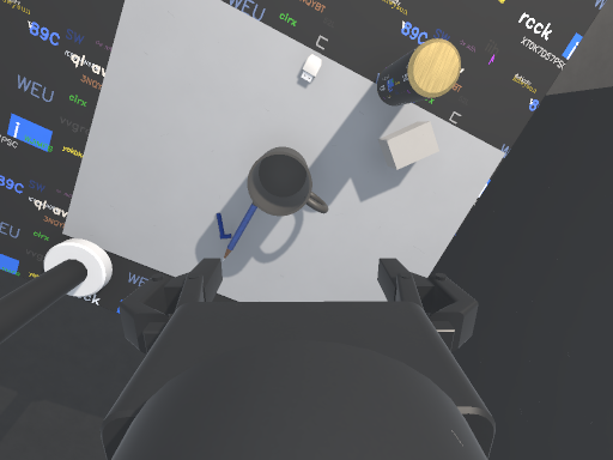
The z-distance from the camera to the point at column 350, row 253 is 51.6 cm.
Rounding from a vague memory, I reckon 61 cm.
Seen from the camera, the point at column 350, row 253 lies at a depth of 51.6 cm.
